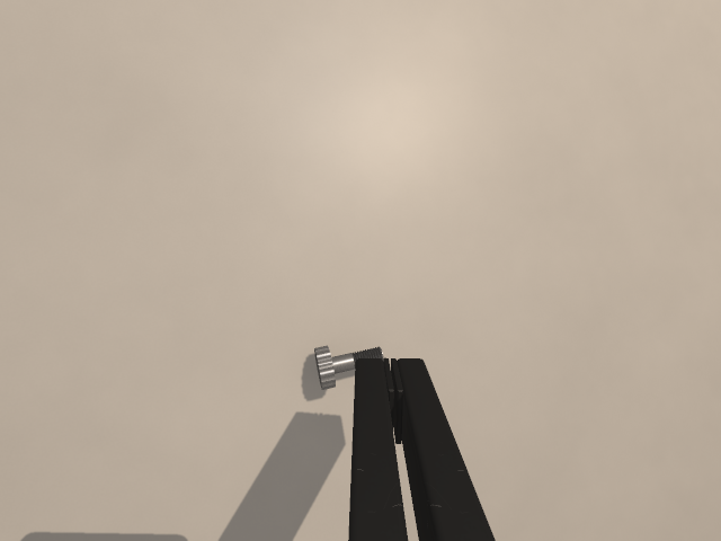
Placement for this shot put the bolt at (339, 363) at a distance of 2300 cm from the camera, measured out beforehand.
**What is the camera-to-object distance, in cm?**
About 15.6 cm, going by the photo. Is 2300 cm a typo?

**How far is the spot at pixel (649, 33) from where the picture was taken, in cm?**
22.9 cm

